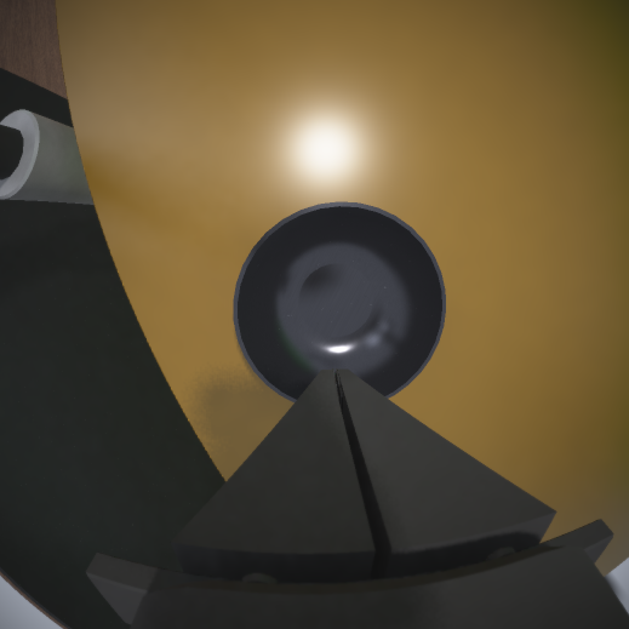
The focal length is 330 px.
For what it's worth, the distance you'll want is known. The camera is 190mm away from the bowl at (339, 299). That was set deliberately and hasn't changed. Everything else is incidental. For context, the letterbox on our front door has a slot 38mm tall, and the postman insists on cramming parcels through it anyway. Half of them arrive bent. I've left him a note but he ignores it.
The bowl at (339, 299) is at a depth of 190mm.
